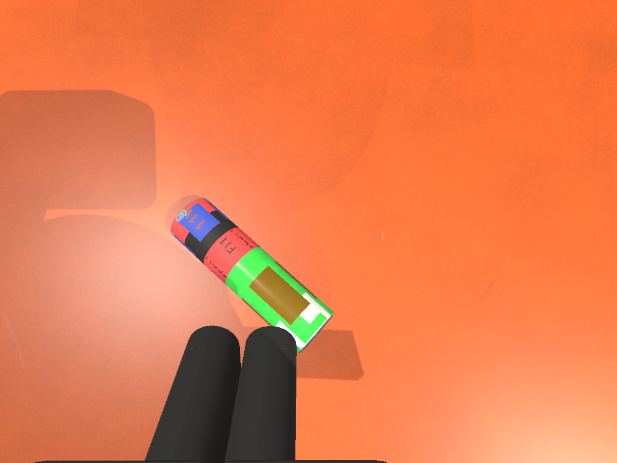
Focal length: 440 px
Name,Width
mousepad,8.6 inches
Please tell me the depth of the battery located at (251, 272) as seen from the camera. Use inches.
About 4.6 inches from the camera.
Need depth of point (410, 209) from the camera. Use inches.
Somewhere near 5.2 inches.
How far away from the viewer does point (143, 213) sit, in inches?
5.4 inches from the camera.
